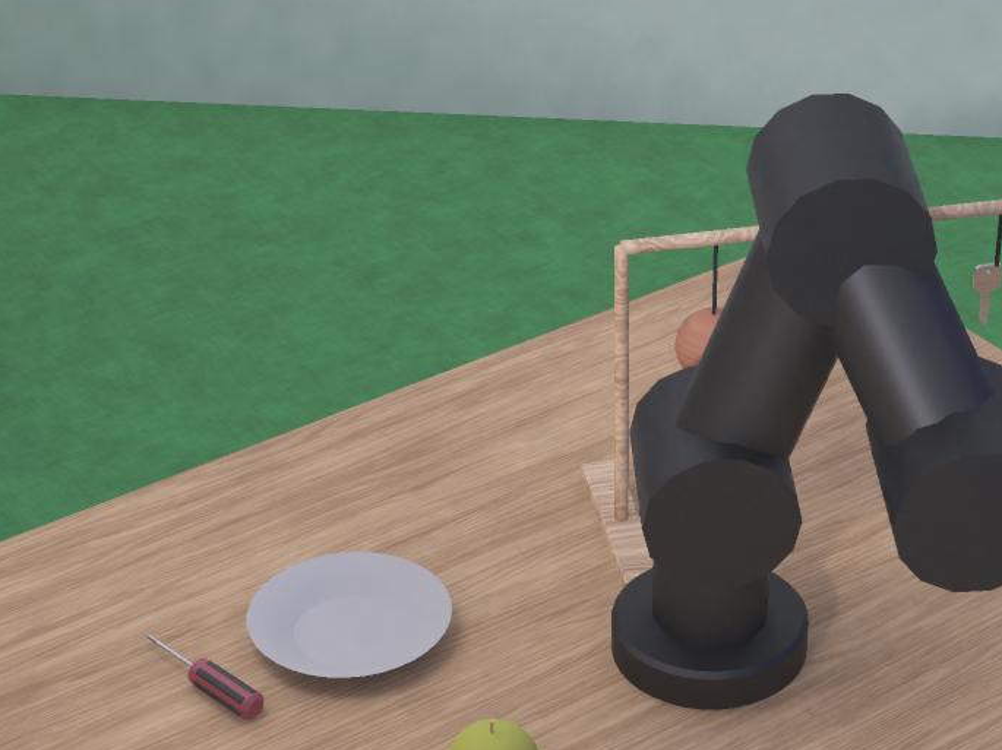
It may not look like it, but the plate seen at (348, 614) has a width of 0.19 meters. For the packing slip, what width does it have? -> 0.19 meters
